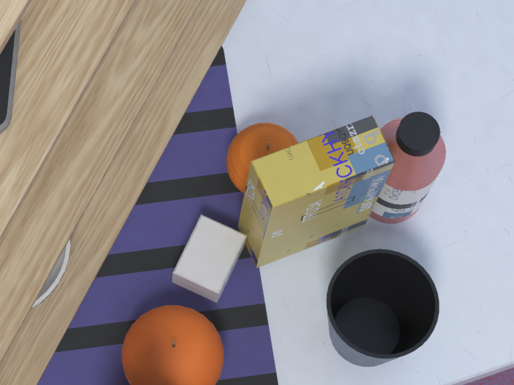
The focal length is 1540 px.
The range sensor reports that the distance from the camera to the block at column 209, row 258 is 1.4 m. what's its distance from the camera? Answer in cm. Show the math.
Depth = 140.0 cm, as given
There's nothing to calculate: the depth is 140.0 cm.
